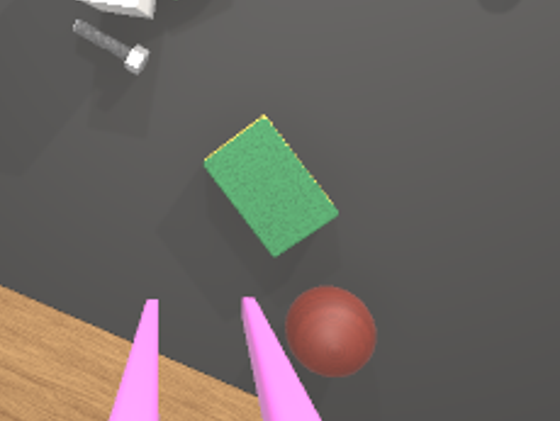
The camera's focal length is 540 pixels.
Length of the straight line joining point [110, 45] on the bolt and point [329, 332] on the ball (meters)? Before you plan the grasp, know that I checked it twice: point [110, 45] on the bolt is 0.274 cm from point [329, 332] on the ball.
Roughly 0.274 m. The 0.274 cm figure must have the wrong number or unit.

